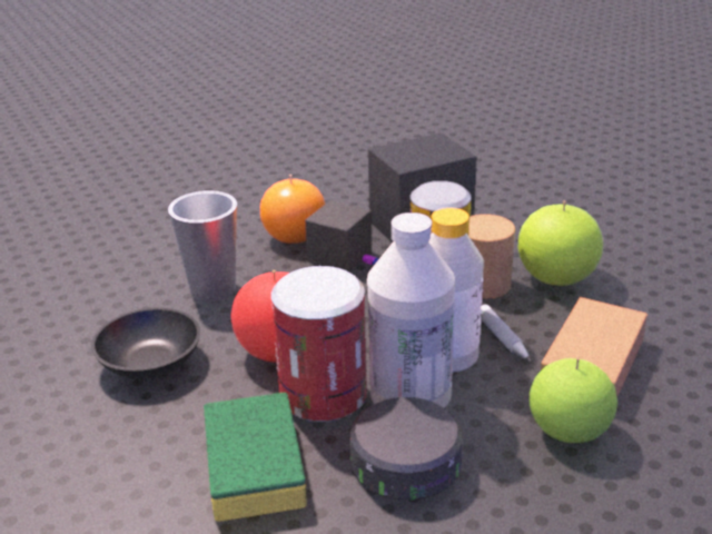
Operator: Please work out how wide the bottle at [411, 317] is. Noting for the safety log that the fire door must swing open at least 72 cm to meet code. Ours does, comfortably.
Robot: 6.7 cm.
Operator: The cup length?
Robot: 10.9 cm.
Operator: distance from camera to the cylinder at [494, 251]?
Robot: 88 cm.
